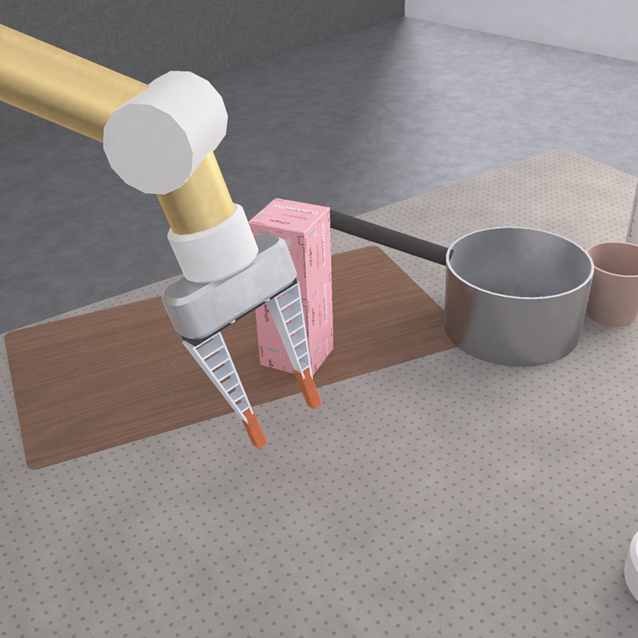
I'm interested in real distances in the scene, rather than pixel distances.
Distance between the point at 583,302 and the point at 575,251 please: 8.7 centimetres.
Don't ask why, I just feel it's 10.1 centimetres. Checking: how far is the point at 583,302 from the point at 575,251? 8.7 centimetres.
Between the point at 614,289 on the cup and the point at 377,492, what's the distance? 40.1 centimetres.
